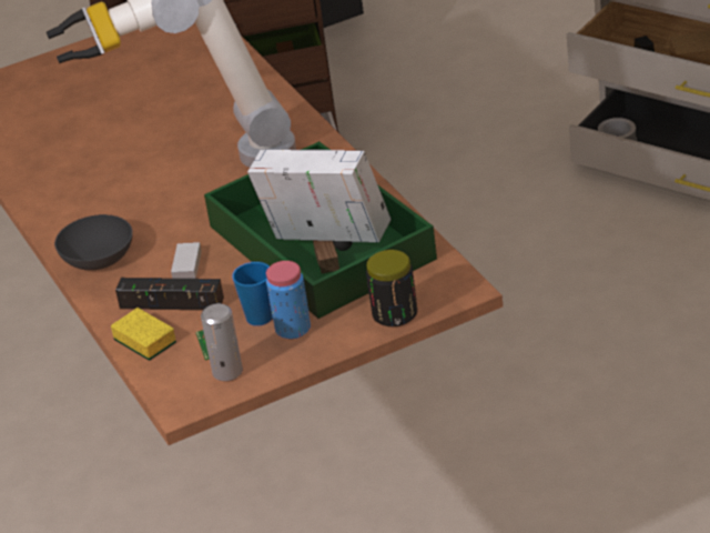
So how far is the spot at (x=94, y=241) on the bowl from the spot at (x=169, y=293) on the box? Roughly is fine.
0.3m

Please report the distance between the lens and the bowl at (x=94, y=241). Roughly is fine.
4m

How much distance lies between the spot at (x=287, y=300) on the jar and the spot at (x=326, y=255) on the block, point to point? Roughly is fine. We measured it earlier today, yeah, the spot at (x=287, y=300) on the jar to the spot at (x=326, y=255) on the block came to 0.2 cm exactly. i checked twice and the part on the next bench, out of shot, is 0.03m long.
I think there's been a mix-up: it looks like 0.2m, not 0.2 cm.

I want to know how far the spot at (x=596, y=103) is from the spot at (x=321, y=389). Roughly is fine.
1.3m

